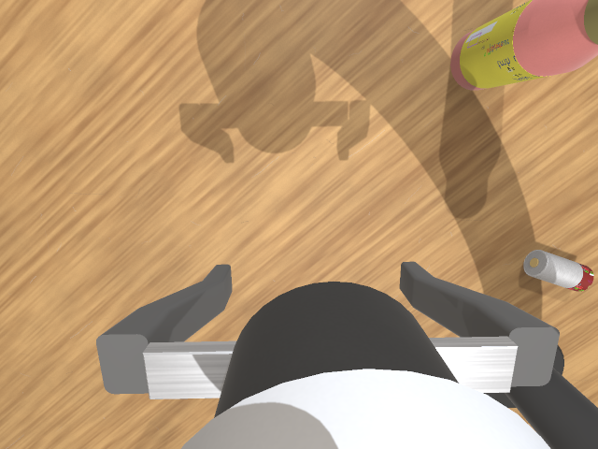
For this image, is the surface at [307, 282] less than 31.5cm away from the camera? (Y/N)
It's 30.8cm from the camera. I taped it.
Y

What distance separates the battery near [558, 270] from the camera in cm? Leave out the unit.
28.7

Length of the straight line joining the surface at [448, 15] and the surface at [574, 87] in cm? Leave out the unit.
12

